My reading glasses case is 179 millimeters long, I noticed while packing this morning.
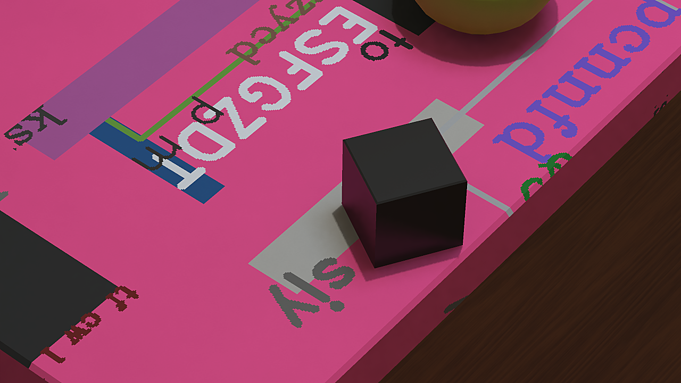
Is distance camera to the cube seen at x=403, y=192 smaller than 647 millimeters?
No

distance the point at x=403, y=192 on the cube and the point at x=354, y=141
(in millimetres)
34 millimeters

